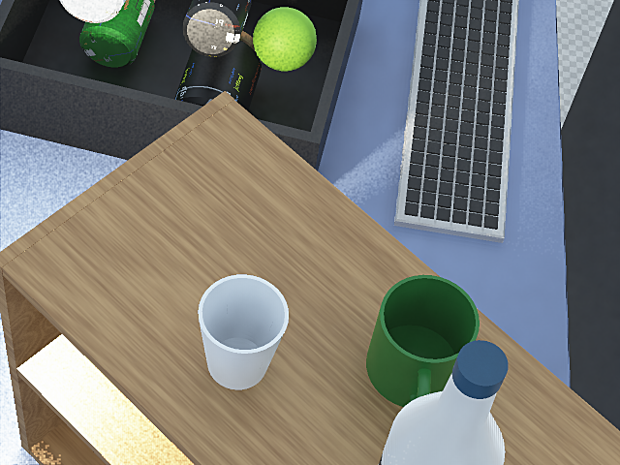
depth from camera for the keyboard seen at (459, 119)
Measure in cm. 177.7cm.
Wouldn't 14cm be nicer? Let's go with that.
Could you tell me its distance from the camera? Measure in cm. 177.7cm.
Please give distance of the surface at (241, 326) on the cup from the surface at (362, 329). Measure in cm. 10.3cm.
